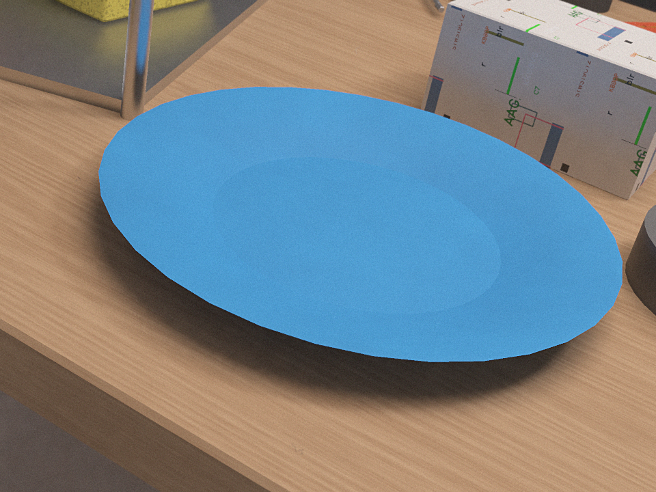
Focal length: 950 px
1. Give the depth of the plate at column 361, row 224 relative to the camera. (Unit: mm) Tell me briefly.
That's 402 millimetres.
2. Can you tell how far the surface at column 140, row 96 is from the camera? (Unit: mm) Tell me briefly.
I'd estimate 448 millimetres.
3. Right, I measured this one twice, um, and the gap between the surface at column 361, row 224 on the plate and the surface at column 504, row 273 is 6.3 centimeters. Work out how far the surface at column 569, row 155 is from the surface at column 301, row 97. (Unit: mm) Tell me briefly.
141 millimetres
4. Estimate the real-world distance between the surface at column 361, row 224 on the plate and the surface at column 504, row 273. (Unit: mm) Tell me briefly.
63 millimetres
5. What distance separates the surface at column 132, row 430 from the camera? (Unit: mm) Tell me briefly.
It's 295 millimetres away.
